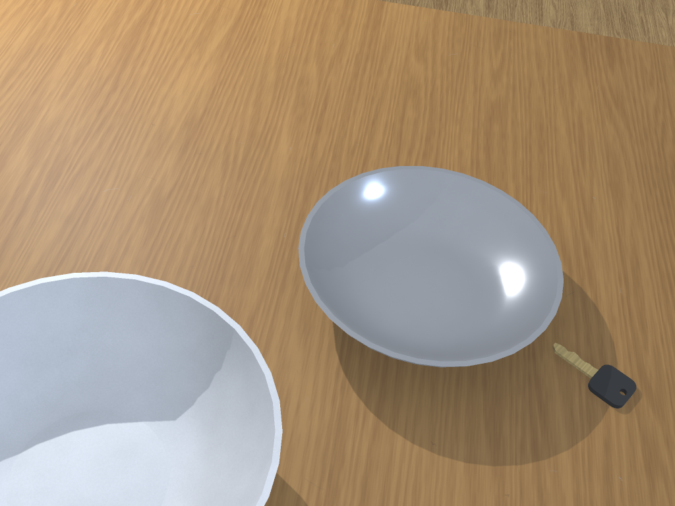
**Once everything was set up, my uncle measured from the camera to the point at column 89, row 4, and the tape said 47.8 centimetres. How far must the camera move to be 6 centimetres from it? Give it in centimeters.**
41.8

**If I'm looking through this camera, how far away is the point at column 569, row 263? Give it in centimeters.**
37.5

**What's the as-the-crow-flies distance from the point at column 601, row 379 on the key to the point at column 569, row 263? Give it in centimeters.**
6.3

